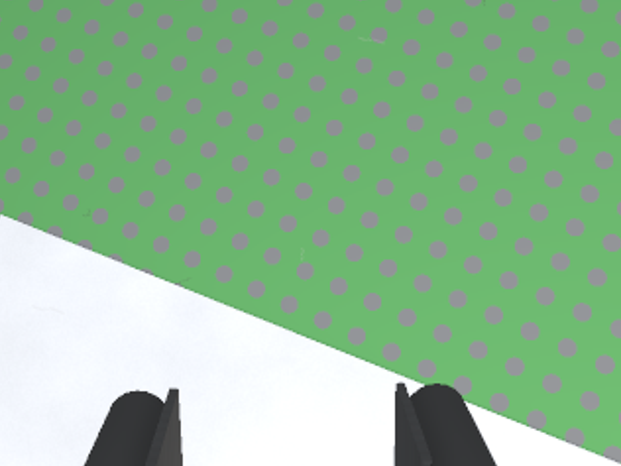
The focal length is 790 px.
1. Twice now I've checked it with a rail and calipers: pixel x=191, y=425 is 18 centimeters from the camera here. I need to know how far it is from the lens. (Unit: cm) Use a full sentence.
The range from the camera to pixel x=191, y=425 is 18 centimeters.
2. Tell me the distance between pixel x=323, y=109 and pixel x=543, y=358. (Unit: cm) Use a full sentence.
Taking depth into account, pixel x=323, y=109 and pixel x=543, y=358 are 7.8 centimeters apart.
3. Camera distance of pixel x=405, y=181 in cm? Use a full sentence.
Seen from the camera, pixel x=405, y=181 lies at a depth of 18.7 centimeters.
